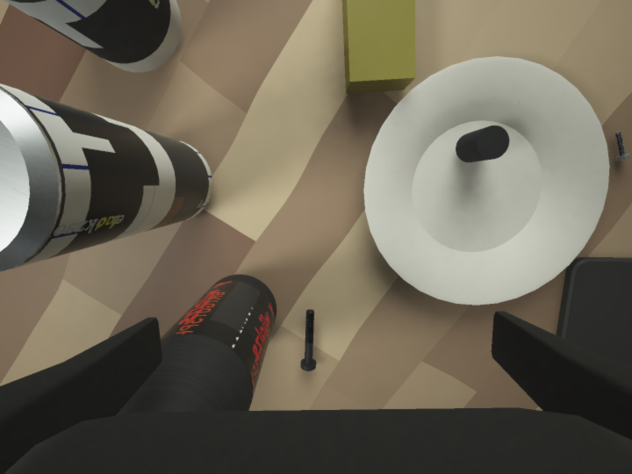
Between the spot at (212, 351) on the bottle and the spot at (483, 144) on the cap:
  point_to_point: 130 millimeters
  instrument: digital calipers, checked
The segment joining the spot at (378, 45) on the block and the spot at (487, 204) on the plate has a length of 90 millimeters.
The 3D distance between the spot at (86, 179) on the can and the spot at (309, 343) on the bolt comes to 126 millimeters.
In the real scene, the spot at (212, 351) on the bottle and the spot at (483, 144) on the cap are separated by 130 millimeters, point to point.
